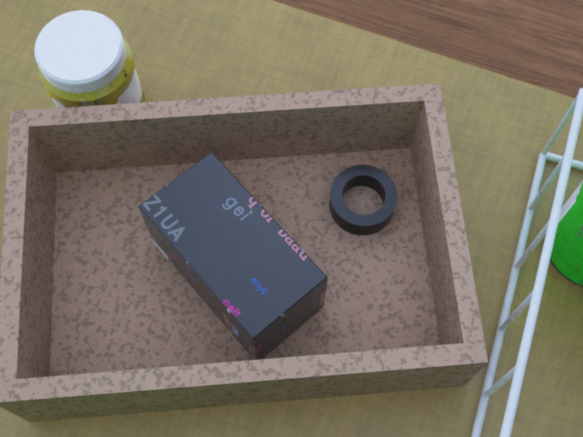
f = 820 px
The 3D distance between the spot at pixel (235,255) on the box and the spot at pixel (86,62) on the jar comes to 0.169 m.
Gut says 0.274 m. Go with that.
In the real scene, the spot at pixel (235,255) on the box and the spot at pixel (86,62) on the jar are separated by 0.169 m, point to point.
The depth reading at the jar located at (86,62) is 0.559 m.
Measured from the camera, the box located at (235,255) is 0.53 m away.
